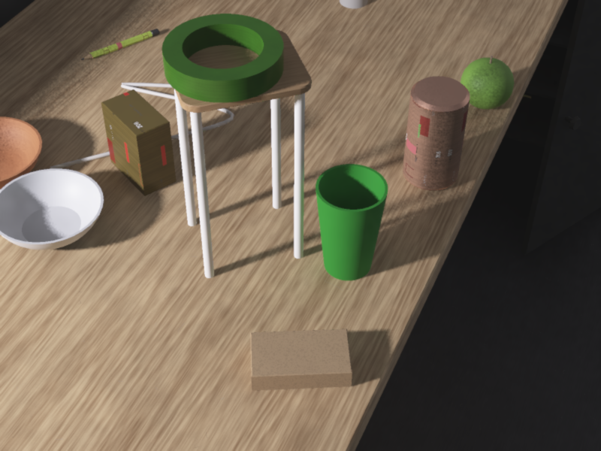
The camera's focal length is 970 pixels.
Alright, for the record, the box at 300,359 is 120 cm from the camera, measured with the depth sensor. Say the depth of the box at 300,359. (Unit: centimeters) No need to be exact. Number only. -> 120
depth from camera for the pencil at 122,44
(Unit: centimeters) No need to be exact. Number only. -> 175
